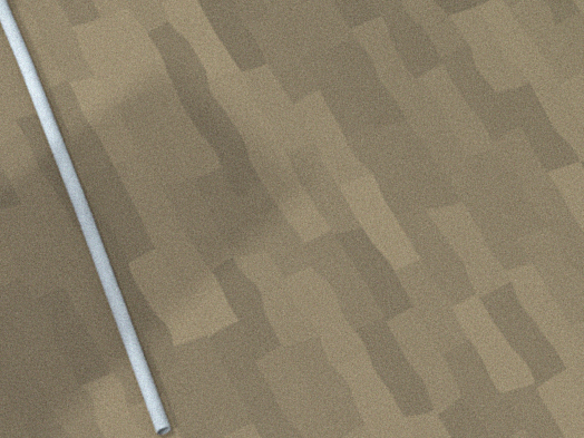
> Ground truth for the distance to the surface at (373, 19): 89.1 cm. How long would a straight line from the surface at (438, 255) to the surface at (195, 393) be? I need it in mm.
approx. 91 mm
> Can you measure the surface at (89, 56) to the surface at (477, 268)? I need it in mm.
approx. 150 mm
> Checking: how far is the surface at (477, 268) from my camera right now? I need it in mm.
approx. 844 mm
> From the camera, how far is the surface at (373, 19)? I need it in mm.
891 mm
